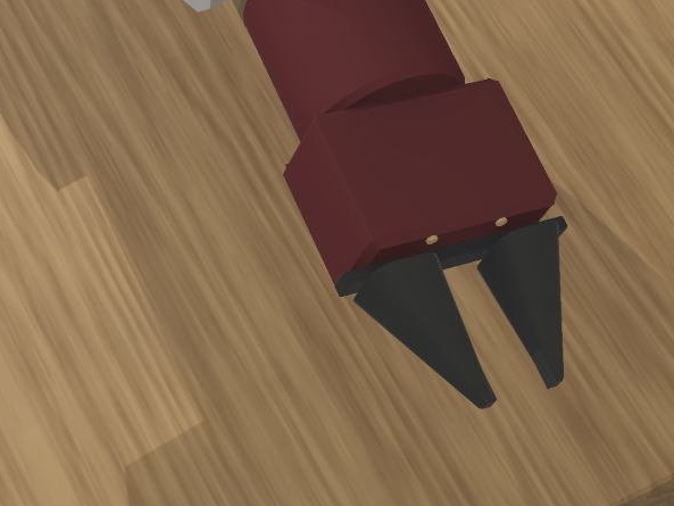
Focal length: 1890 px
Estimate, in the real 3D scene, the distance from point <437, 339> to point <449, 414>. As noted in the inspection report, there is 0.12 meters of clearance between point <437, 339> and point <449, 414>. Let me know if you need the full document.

0.12 meters

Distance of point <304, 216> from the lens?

0.638 meters

